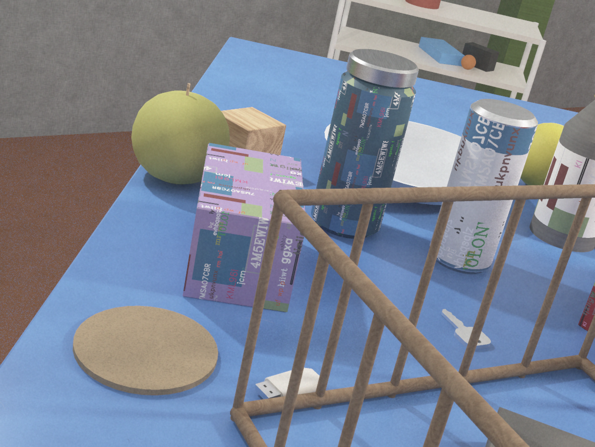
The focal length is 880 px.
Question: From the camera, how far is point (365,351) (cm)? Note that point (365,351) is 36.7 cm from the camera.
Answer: 36.7

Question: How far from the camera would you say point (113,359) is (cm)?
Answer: 51.6

